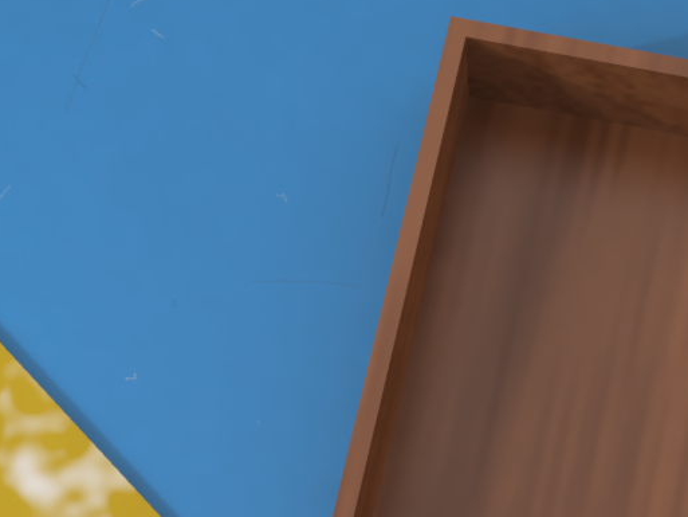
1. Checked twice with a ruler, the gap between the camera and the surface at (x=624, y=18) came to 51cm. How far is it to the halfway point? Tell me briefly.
Going by the figure you gave, it's 25.5cm.
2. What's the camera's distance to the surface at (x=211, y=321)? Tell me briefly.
The depth is 49.2cm.
